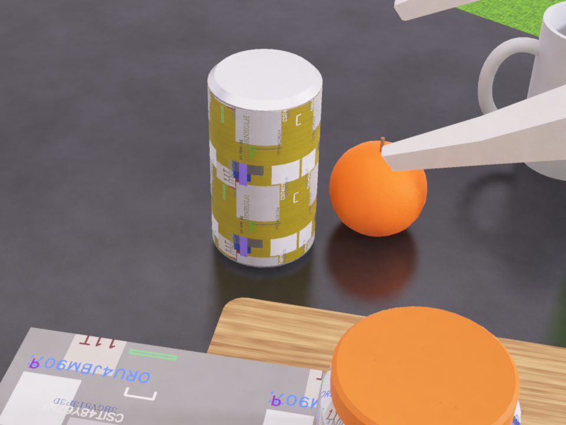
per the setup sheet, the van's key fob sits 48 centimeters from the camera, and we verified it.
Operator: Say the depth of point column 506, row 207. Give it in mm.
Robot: 668 millimetres.
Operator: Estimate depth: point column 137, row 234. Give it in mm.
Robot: Looks like 637 millimetres.
